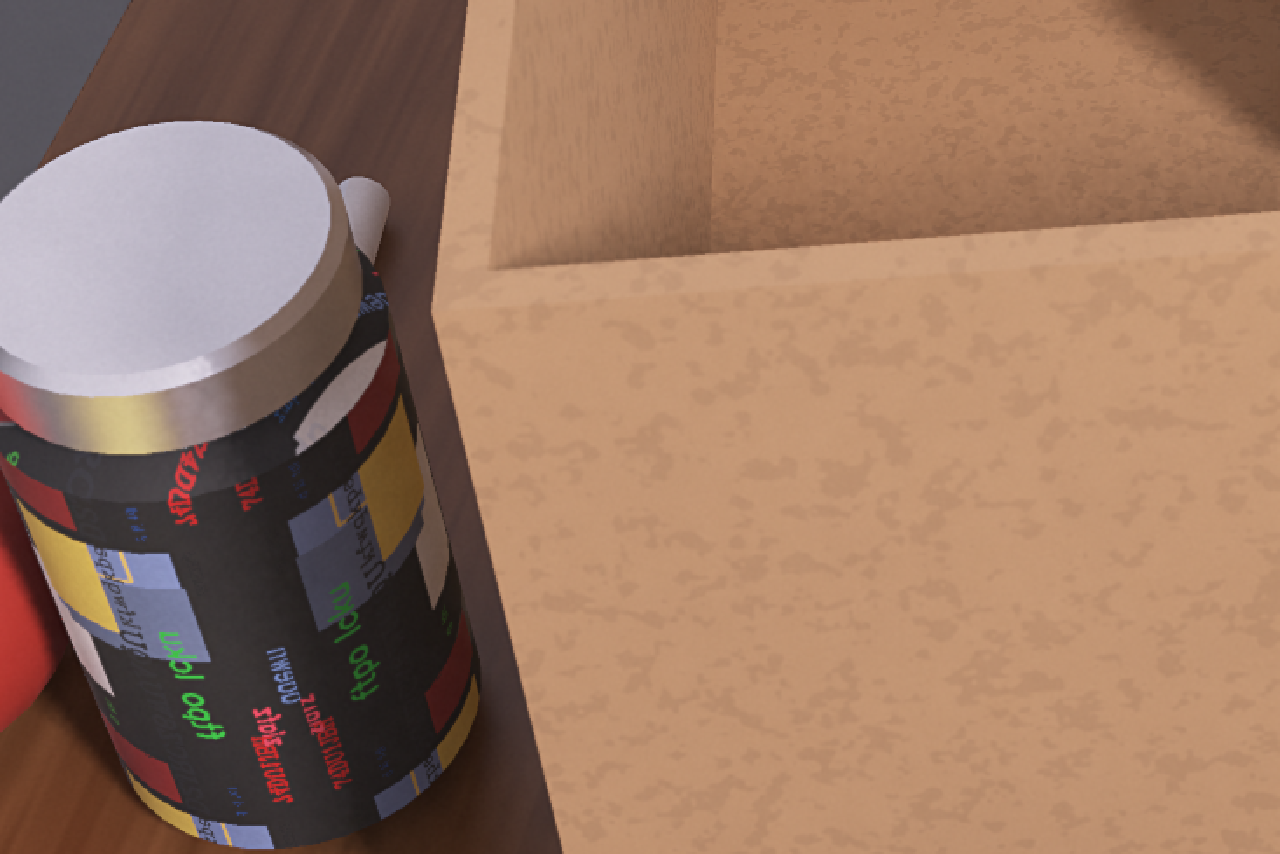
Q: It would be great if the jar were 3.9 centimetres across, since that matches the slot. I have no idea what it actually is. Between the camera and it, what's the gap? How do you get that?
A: Physical size ≈ 5.8 cm
Edges: (30, 537), (422, 434)
Size in the image = √((422 − 30)² + (537 − 434)²) = 405 px
Focal length ≈ 3050 px
Distance from the camera = focal length × physical size / size in the image = 3050 × 5.8 / 405 = 43.7 cm
